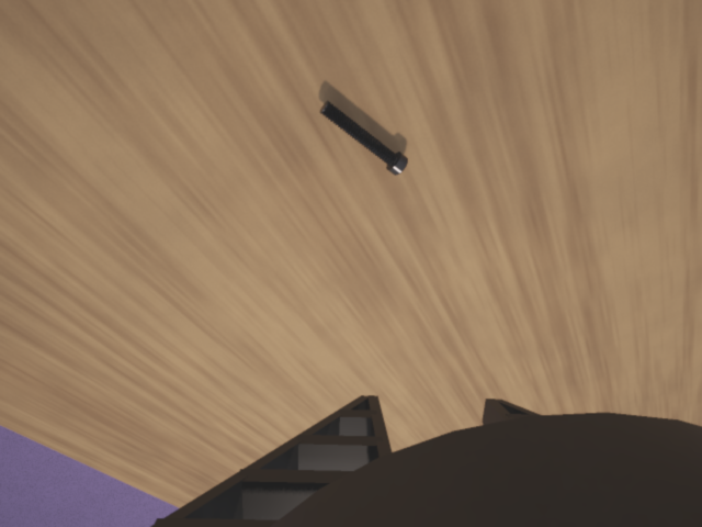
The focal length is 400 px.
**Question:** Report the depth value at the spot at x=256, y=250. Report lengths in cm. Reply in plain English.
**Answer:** Estimated at 20 cm.

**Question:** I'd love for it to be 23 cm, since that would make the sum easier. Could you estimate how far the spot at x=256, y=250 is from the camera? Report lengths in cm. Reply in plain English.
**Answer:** Depth: 20 cm.

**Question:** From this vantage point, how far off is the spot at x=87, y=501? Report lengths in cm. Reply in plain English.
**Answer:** Roughly 211 cm.

